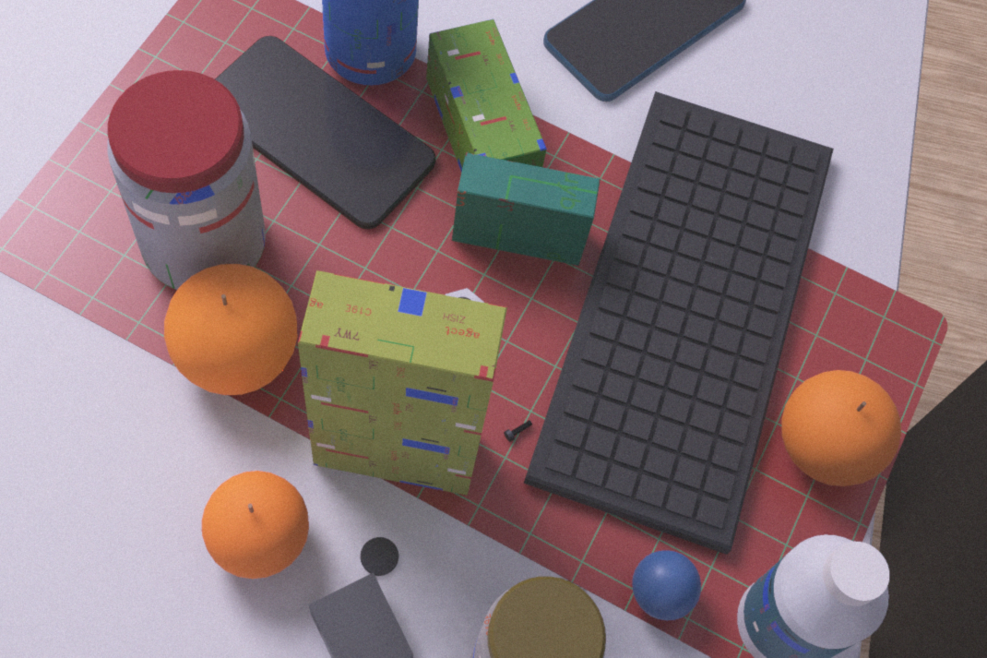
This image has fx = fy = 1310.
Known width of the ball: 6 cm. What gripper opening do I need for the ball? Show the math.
Real size ~ 6.0 cm (given)
Answer: 6.0 cm
